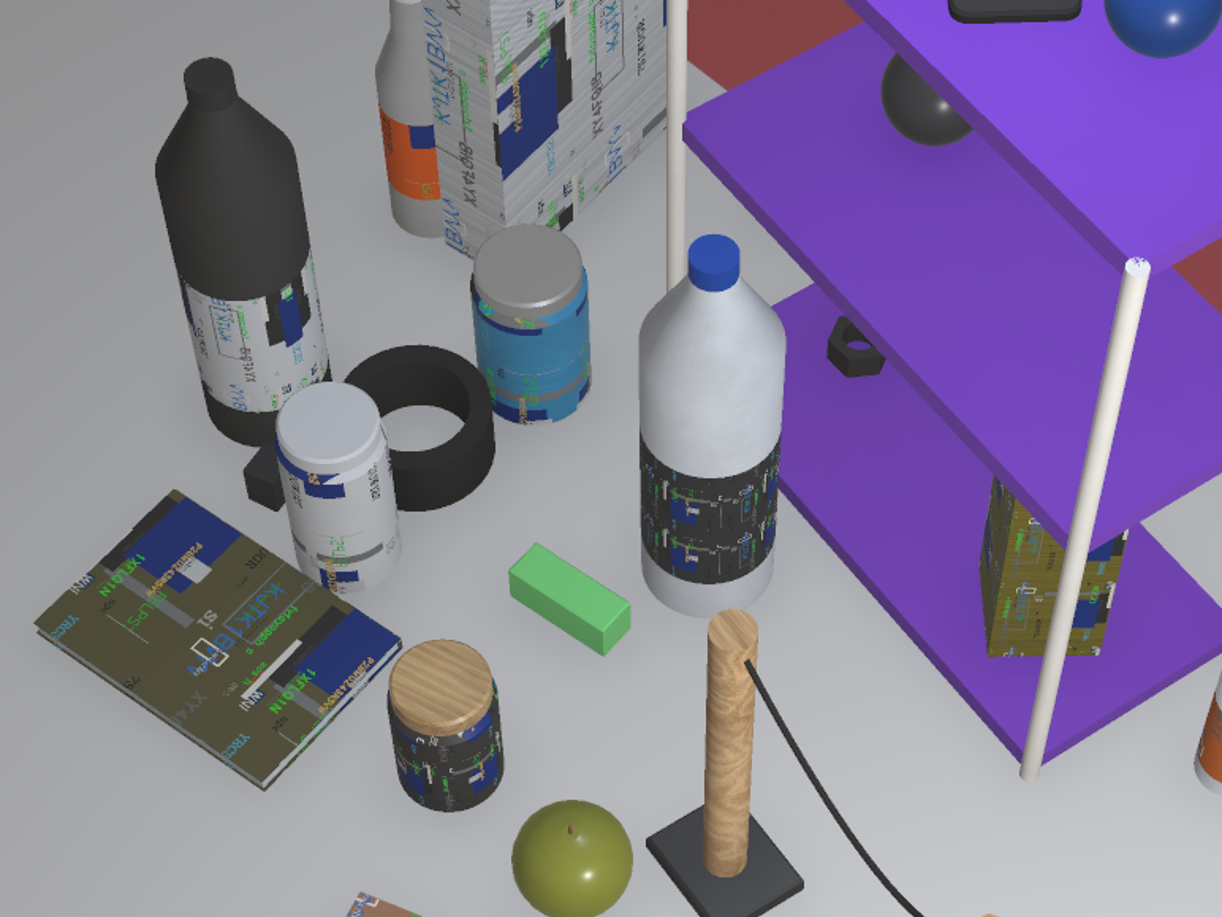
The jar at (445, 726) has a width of 0.07 m.
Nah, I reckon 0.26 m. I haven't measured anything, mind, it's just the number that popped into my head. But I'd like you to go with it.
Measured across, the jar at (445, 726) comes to 0.07 m.
